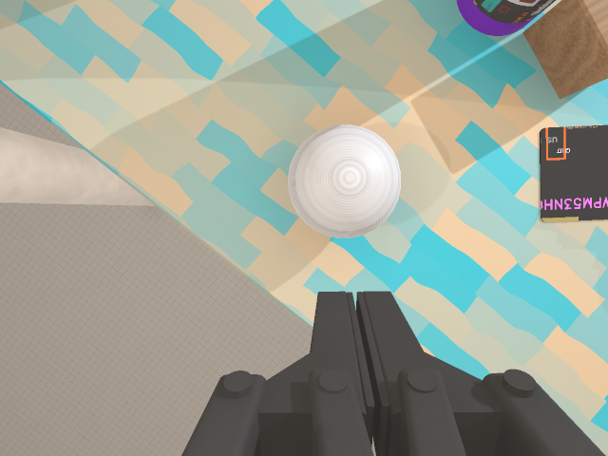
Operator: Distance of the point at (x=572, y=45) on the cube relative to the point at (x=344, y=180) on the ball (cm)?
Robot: 13.8 centimeters.
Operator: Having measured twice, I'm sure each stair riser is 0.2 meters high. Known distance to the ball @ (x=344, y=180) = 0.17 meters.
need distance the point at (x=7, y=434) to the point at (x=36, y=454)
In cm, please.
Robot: 9.6 centimeters.
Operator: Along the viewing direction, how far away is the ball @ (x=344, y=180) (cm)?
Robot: 17 centimeters.
